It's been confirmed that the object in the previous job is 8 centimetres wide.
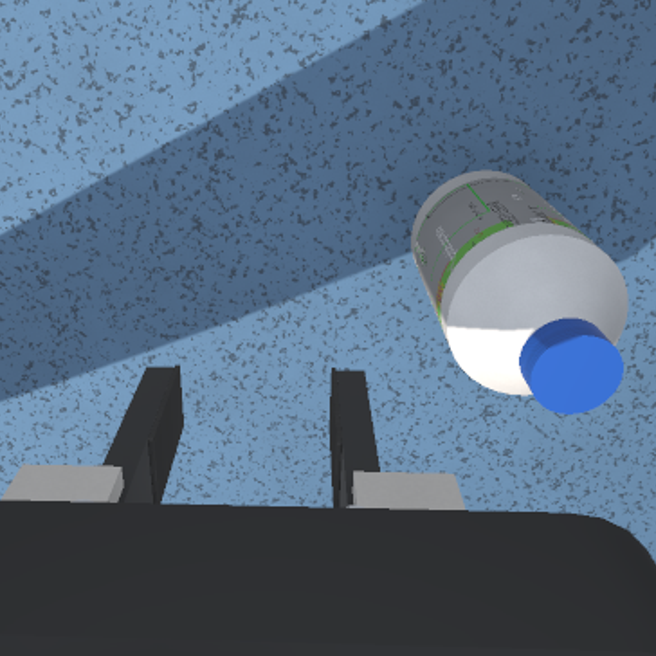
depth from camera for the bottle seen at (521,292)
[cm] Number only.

24.6

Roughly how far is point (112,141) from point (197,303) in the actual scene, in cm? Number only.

9.3

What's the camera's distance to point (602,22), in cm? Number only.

31.3

